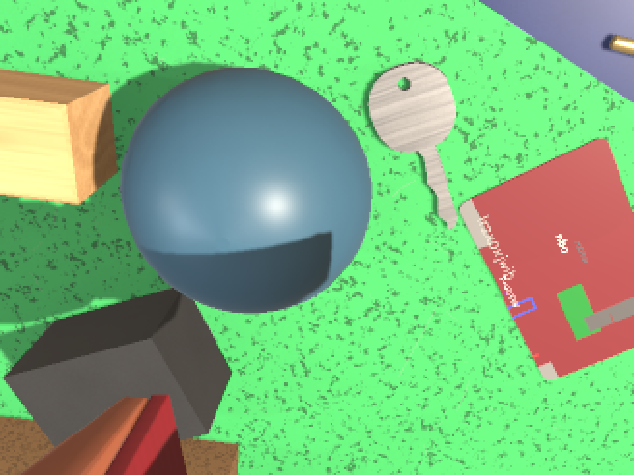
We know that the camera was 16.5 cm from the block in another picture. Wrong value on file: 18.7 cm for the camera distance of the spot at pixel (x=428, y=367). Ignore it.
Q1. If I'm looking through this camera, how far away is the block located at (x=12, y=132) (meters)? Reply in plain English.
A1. Close to 0.195 metres.

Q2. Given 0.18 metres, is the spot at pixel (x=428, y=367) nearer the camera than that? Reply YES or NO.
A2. NO.

